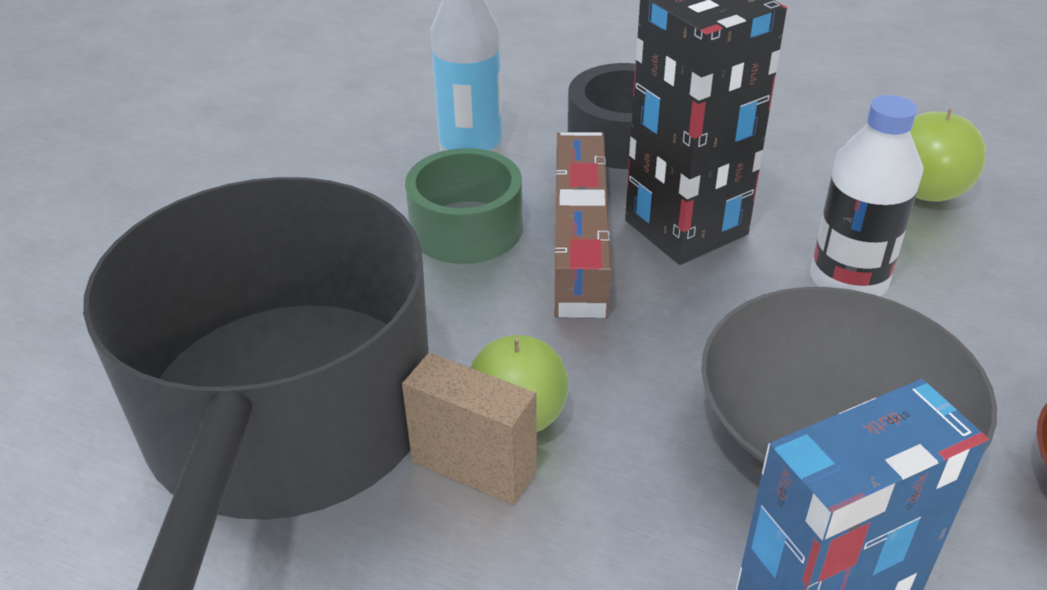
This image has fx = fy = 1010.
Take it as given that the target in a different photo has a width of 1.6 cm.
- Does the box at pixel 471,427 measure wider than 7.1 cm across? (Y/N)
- Y
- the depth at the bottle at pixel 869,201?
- approx. 69.5 cm
